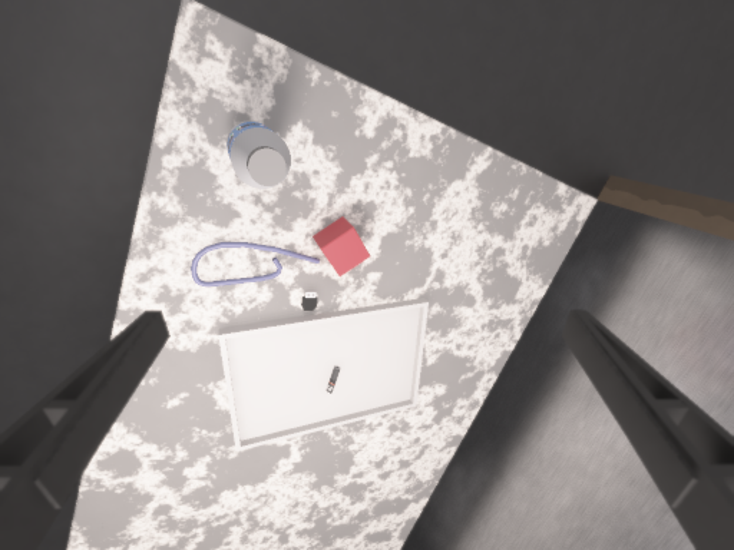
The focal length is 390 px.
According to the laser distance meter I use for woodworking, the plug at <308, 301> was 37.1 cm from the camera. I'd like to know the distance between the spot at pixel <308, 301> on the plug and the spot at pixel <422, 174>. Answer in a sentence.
It comes to 16 cm.
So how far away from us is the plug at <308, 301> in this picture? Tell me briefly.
Depth: 37.1 cm.
